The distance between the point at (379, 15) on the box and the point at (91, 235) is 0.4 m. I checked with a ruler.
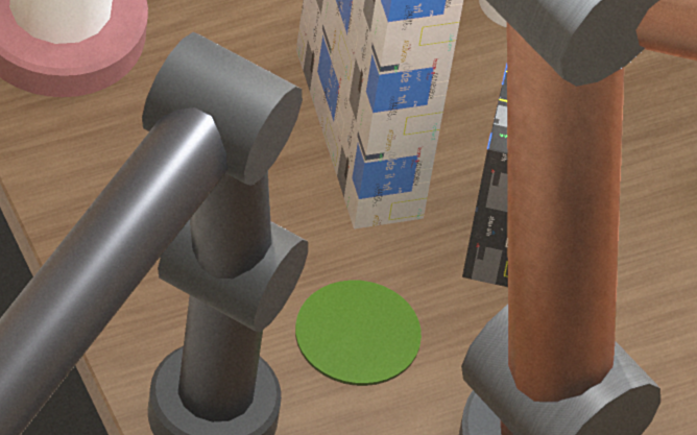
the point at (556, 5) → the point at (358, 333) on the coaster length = 0.6 m.
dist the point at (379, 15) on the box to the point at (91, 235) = 0.4 m.
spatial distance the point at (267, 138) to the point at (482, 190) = 0.4 m.
